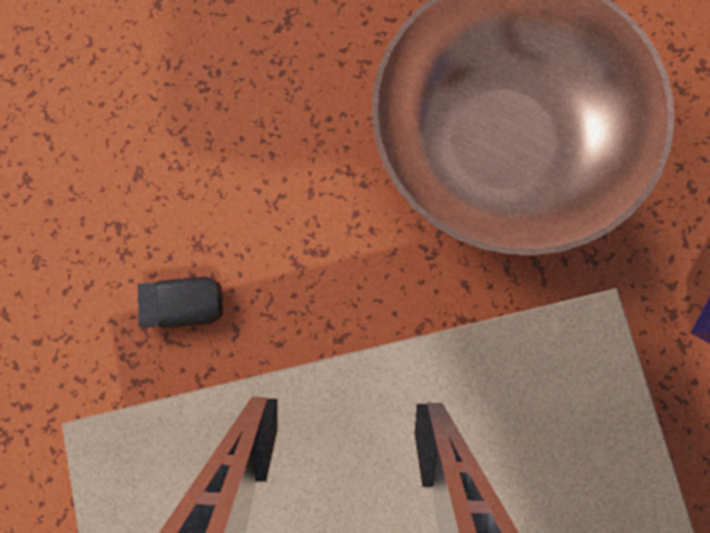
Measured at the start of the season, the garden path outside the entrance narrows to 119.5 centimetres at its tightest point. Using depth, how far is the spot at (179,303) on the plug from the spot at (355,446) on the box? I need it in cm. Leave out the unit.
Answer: 13.1
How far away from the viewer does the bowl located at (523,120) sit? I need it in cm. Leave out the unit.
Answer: 33.3
